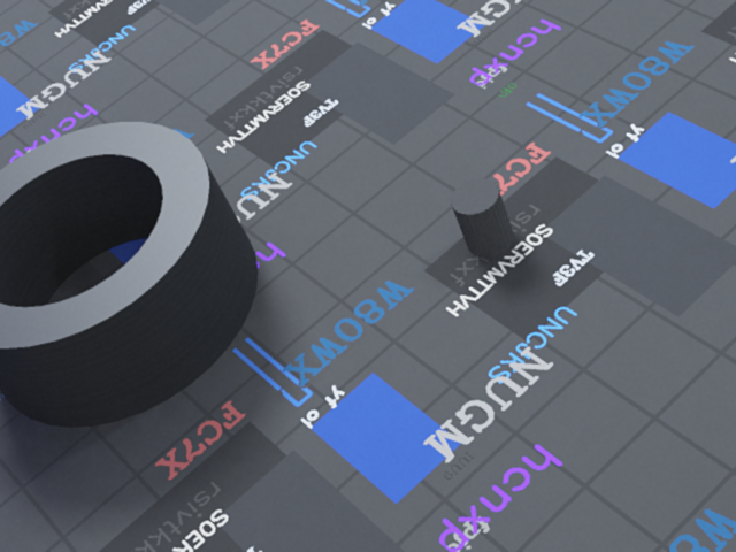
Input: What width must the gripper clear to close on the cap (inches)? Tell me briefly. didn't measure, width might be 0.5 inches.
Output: Probably around 0.7 inches.
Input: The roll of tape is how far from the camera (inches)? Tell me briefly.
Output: Approximately 17.7 inches.
